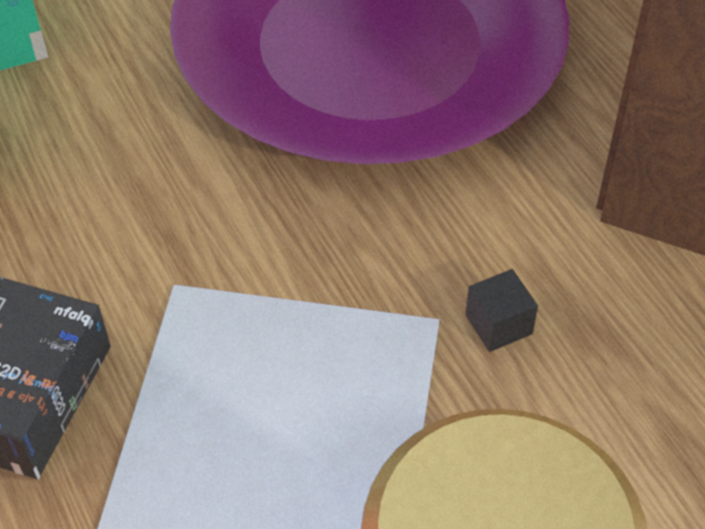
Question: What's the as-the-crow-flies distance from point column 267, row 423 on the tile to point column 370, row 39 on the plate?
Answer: 7.6 inches

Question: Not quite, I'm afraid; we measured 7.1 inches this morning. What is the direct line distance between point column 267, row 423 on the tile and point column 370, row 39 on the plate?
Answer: 7.1 inches

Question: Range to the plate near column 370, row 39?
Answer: 20.3 inches

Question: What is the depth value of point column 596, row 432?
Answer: 16.1 inches

